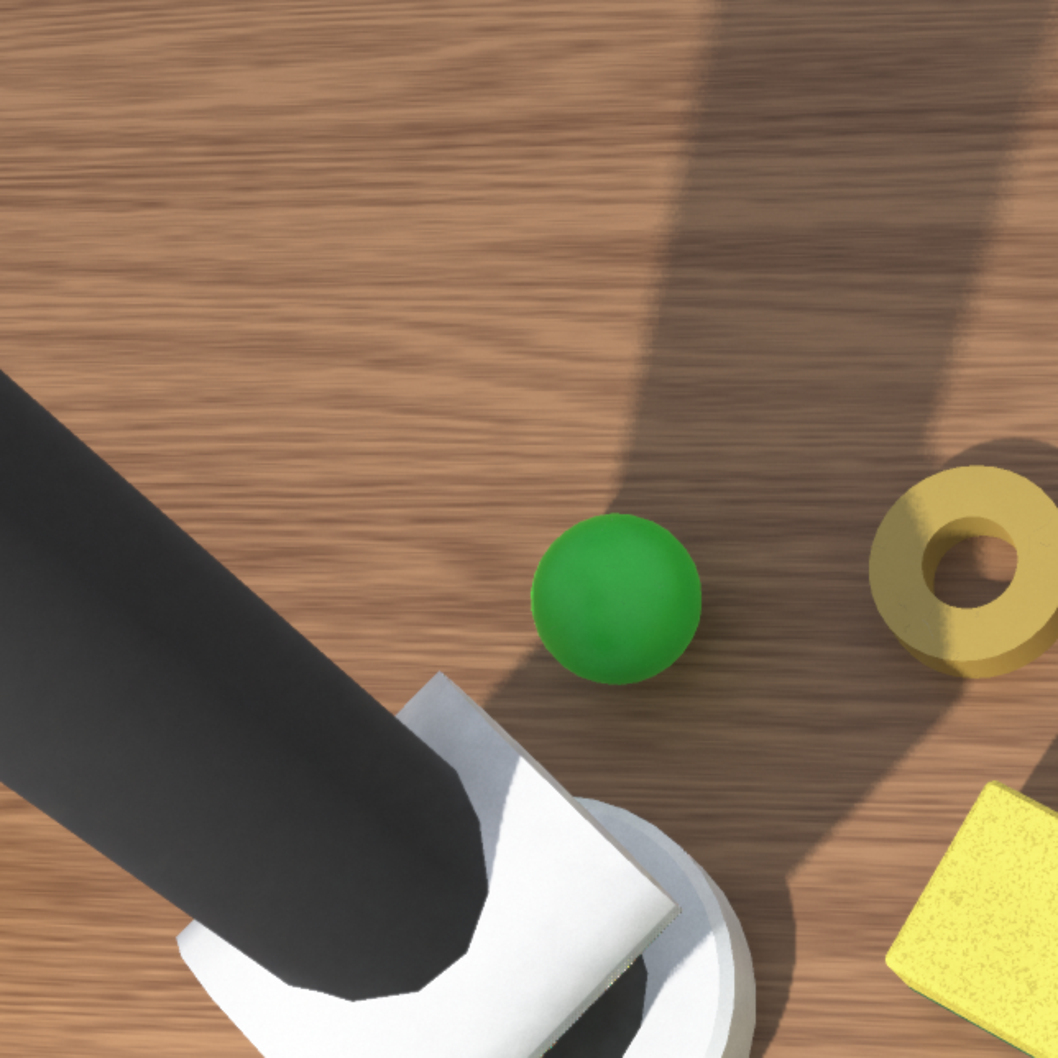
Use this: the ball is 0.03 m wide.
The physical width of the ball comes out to 0.03 m.
